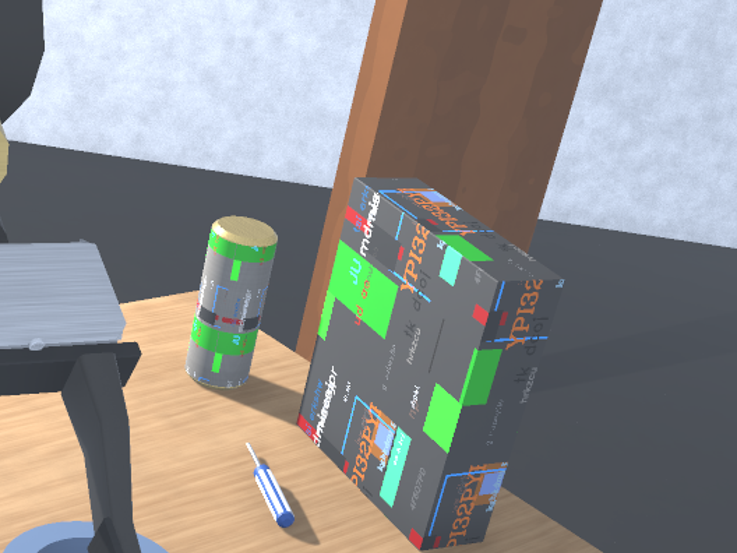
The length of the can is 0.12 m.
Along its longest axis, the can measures 0.12 m.
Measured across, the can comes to 0.044 m.
